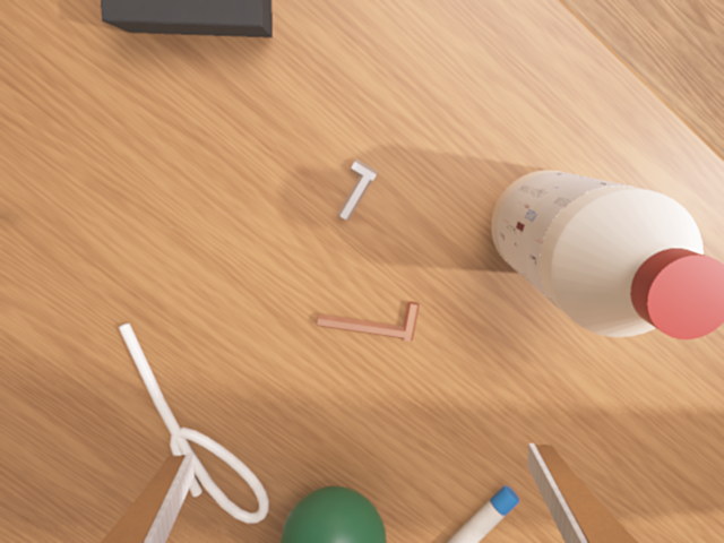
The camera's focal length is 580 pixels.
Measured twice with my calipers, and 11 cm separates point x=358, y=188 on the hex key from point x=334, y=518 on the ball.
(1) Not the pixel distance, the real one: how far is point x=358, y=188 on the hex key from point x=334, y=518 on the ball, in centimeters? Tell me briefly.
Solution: Based on your figure, 11 cm.
